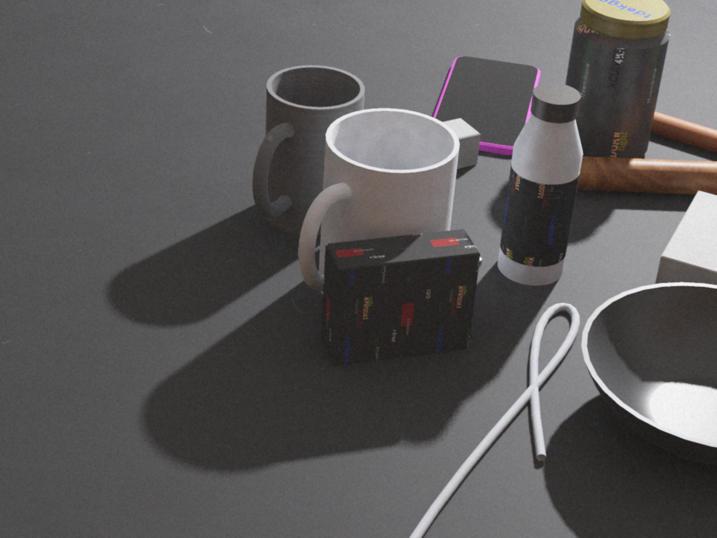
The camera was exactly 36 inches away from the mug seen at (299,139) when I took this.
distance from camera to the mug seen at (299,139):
36 inches
